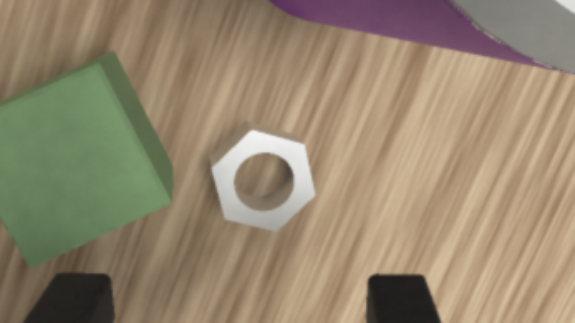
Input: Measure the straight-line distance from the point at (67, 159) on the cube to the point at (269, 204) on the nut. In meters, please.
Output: Looks like 0.06 m.
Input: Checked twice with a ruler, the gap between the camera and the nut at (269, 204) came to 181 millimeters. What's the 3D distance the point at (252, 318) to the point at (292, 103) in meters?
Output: It comes to 0.067 m.
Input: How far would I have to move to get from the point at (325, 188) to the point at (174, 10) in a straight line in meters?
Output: Straight line: 0.066 m.
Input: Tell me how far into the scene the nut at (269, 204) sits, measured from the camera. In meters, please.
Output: It's 0.181 m.
